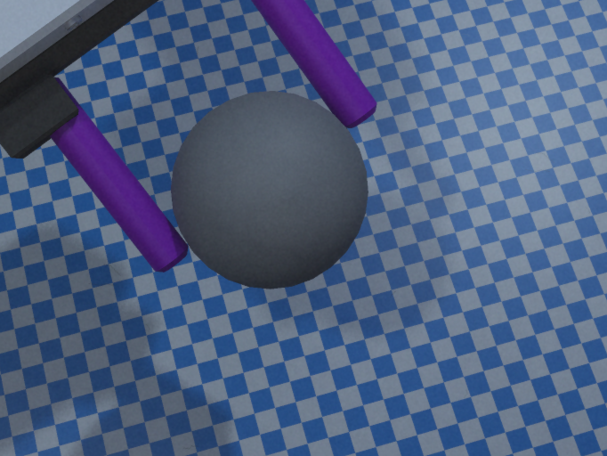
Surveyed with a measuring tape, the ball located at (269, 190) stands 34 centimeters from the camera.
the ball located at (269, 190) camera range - 34 centimeters.
